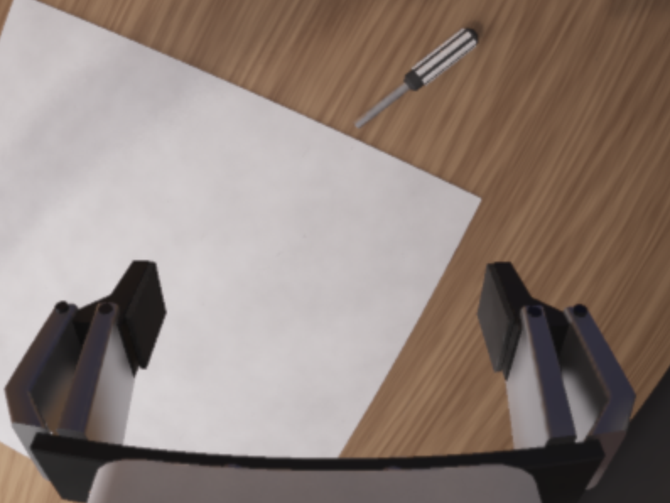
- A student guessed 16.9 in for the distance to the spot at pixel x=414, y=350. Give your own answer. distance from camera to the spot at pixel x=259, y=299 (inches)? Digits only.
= 16.1
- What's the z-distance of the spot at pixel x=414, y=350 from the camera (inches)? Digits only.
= 16.7
